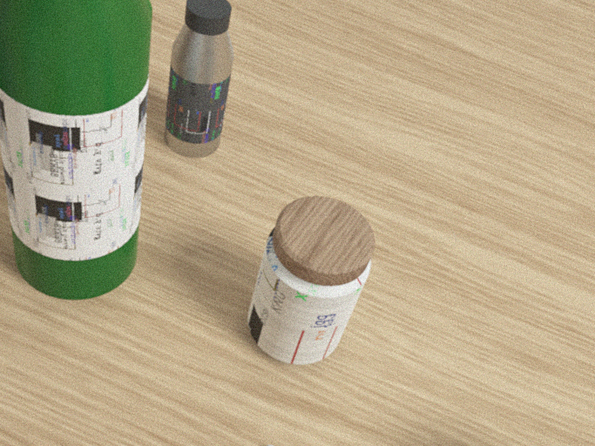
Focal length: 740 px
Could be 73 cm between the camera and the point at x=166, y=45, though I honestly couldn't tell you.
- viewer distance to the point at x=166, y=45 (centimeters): 65
